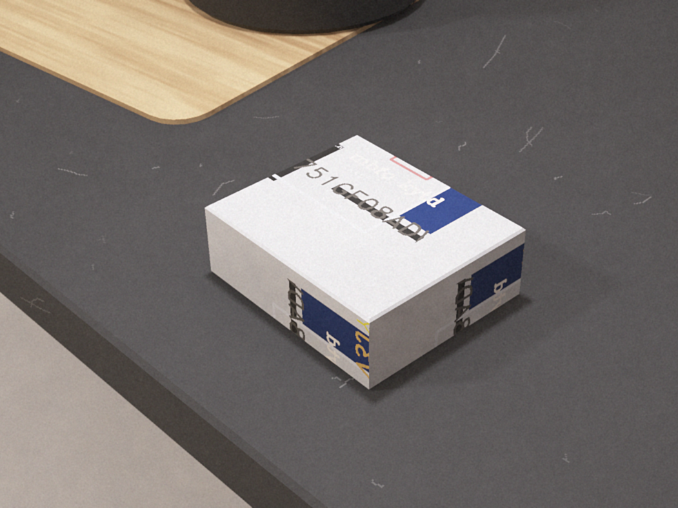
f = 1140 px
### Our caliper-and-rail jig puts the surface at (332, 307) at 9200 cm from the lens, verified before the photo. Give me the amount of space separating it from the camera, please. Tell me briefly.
It looks closer to 35.2 cm, so I'd double-check that 9200 cm.

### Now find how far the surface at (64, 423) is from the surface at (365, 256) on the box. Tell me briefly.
About 93.4 cm.

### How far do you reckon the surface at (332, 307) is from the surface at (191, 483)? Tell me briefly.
84.8 cm

